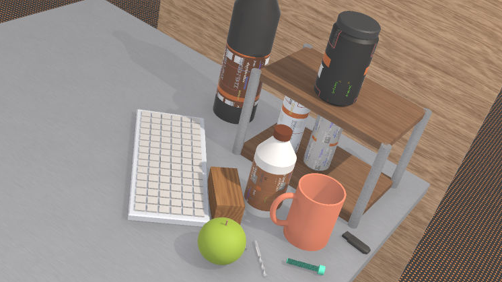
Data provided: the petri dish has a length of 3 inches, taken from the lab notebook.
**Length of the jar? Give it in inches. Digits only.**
6

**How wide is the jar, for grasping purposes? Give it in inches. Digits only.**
3

